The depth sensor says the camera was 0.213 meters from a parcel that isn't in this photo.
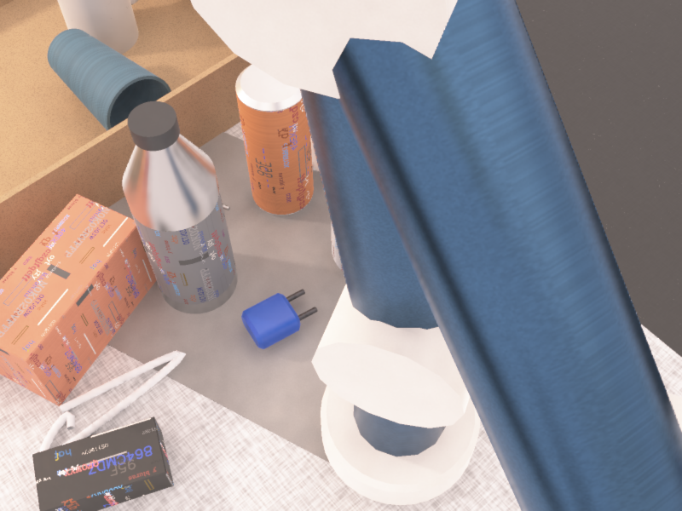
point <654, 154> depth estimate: 1.75 meters.
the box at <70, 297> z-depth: 0.559 meters.
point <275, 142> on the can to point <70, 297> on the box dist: 0.186 meters.
